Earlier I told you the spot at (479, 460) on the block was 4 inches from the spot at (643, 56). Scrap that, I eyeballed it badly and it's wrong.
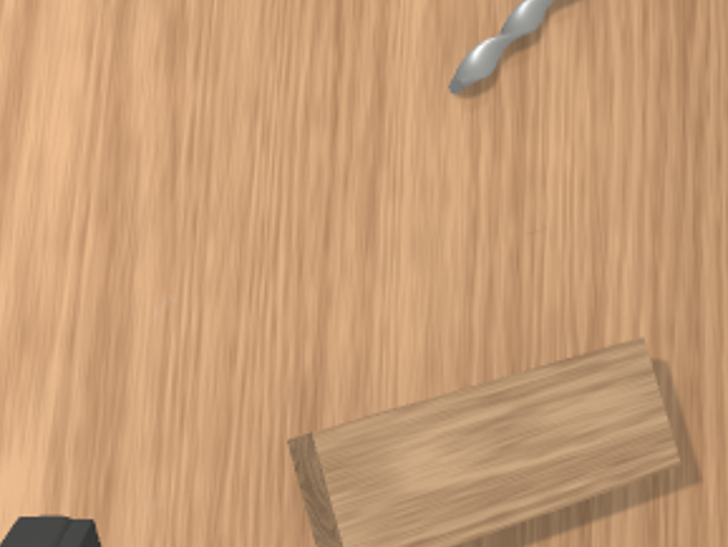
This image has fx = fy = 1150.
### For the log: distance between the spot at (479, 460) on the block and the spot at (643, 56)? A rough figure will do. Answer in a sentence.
My estimate is 5 inches.

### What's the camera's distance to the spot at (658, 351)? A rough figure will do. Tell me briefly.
Somewhere near 11 inches.

